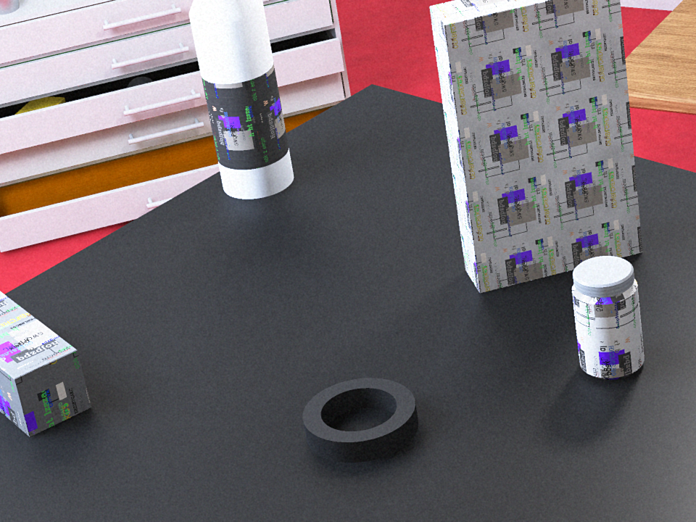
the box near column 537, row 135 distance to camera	221 cm.
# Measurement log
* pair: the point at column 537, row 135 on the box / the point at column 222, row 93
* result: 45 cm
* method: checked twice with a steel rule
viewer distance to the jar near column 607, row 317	205 cm.
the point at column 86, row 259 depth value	247 cm.
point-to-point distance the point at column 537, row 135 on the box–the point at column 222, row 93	45 cm.
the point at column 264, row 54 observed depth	247 cm.
